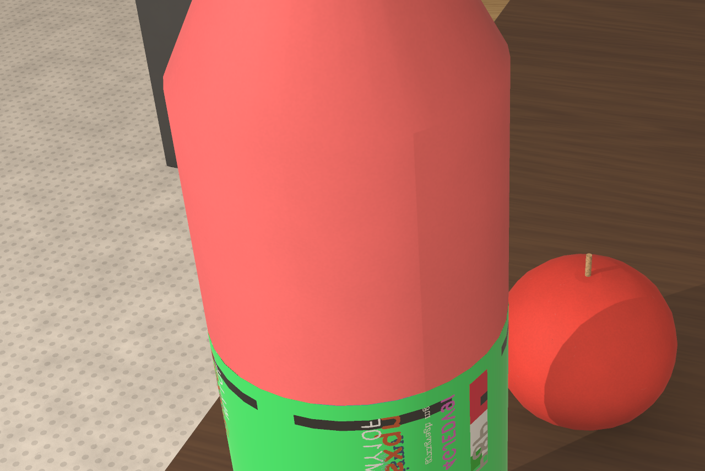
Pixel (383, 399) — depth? 0.292 m.
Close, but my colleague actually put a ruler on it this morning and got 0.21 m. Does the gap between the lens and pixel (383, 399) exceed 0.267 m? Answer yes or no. No.
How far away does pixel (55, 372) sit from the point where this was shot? 1.126 m.
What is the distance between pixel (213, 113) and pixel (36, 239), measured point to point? 1.198 m.
